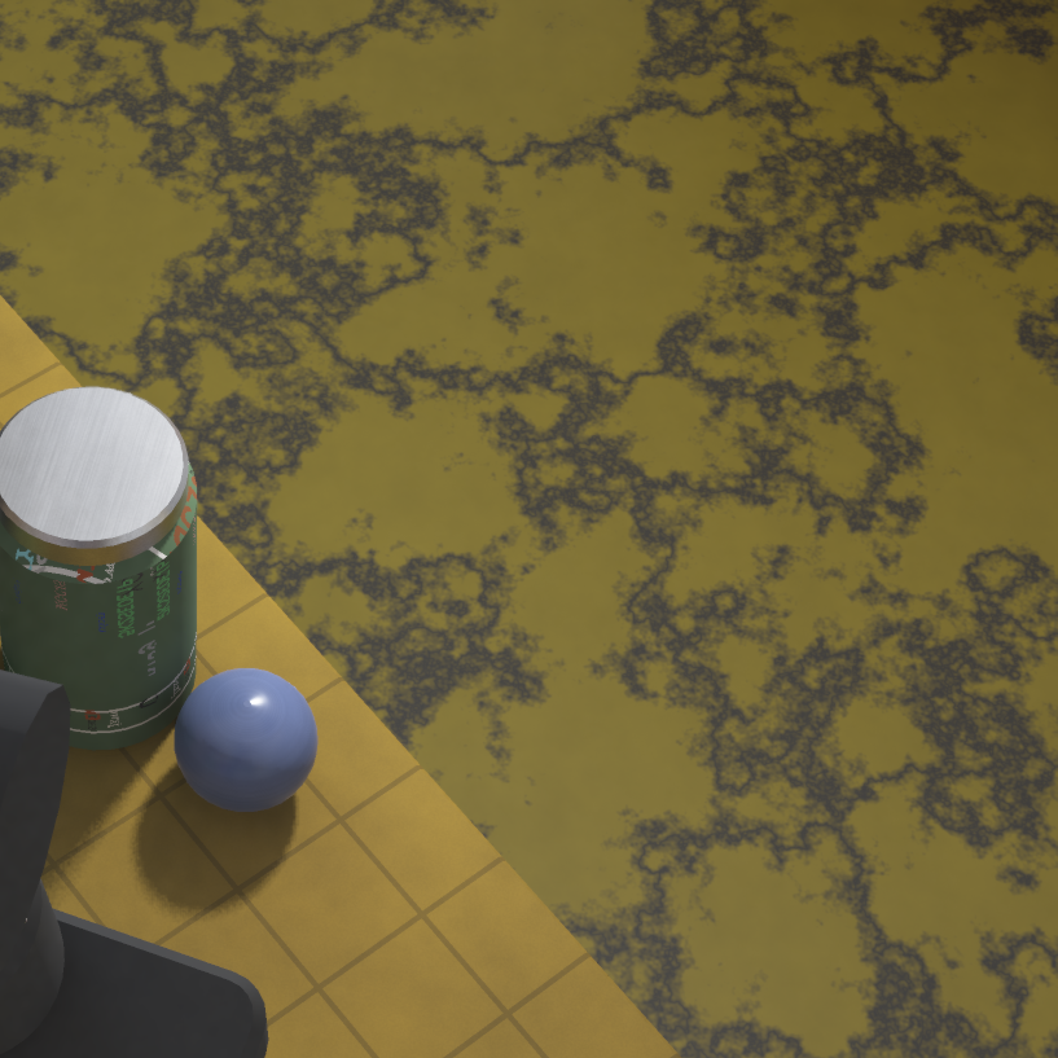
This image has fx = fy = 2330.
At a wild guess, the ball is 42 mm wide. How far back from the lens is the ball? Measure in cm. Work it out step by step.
Actual span ≈ 5.4 cm
Opposite edges: (175, 740), (316, 740)
Span in pixels = 316 - 175 = 141 px
Distance from the camera = focal length * actual span / span in pixels = 2330 * 5.4 / 141 = 89.2 cm
